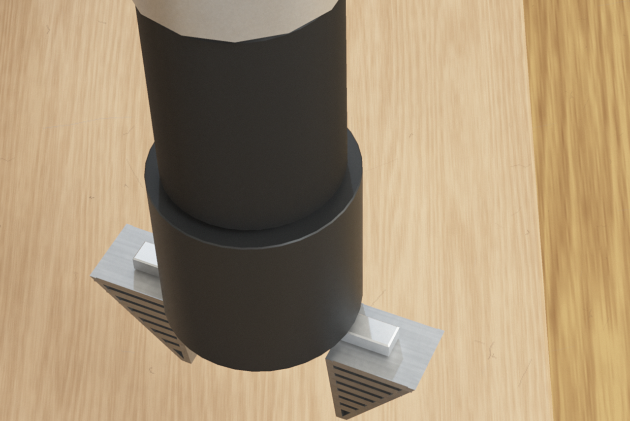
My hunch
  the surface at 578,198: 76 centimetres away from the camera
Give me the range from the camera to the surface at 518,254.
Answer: Approx. 76.1 centimetres
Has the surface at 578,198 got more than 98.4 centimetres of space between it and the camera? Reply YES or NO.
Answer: YES
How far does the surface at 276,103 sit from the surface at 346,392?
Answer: Approx. 14.3 centimetres
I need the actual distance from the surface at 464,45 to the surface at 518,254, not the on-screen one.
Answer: Approx. 12.4 centimetres
